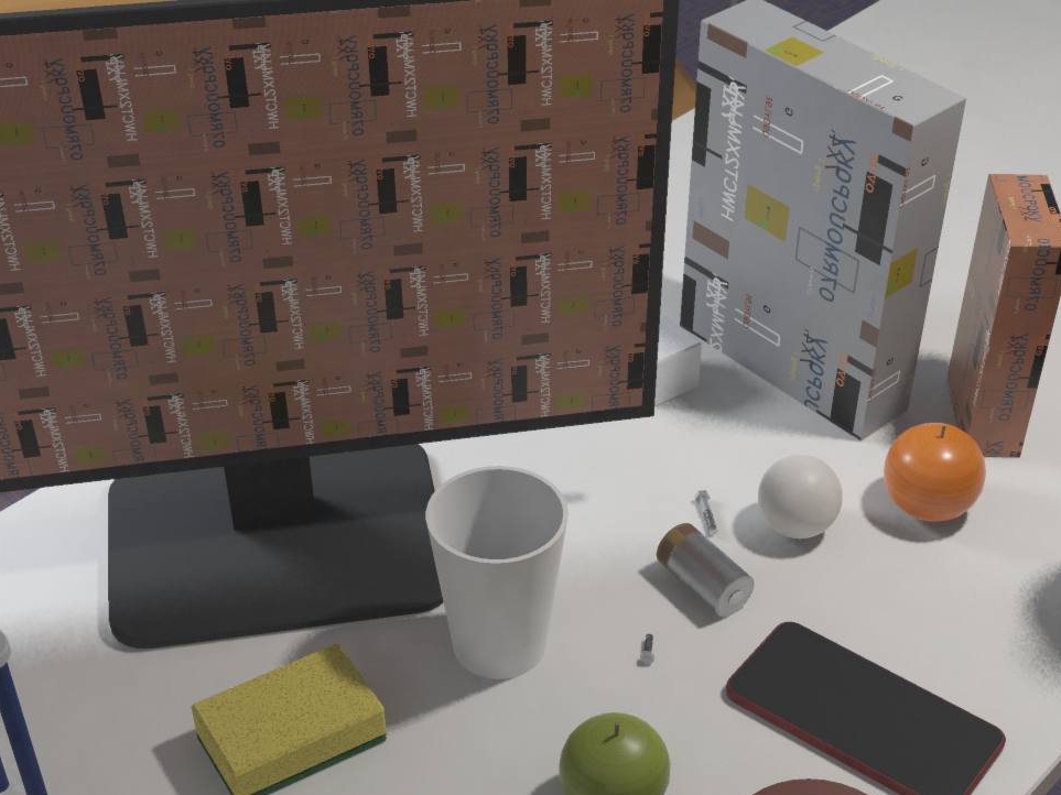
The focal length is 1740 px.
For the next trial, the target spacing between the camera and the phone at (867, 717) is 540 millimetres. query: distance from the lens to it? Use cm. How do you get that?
Physical size ≈ 15.9 cm
Edge pixels: (753, 652), (980, 778)
Size in the image = √((980 - 753)² + (778 - 652)²) = 260 px
Depth = focal length × physical size / size in the image = 1740 × 15.9 / 260 = 106.4 cm
